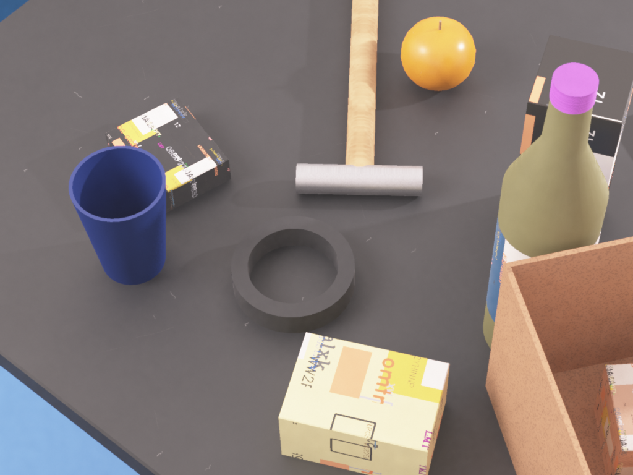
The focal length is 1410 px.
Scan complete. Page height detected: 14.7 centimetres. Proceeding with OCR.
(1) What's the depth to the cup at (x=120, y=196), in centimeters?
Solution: Around 118.7 centimetres
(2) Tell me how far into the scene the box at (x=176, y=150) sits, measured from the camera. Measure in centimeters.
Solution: Around 124.3 centimetres
